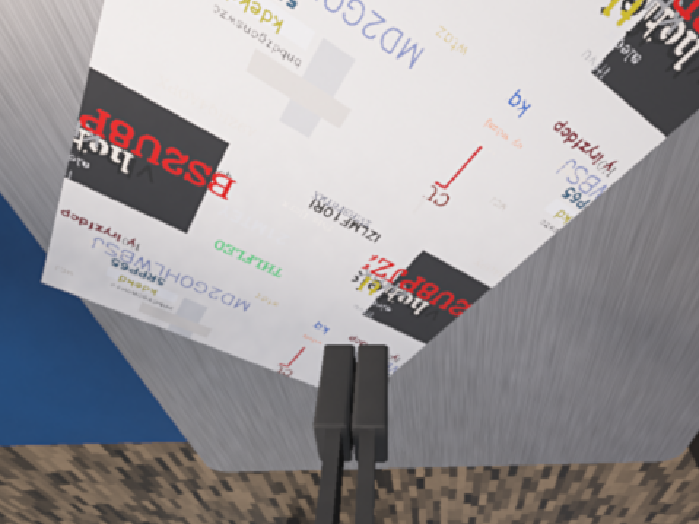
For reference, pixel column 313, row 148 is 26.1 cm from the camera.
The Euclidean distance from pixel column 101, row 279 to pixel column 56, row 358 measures 12.2 cm.
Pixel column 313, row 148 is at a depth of 26.1 cm.
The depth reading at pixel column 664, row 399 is 39.1 cm.
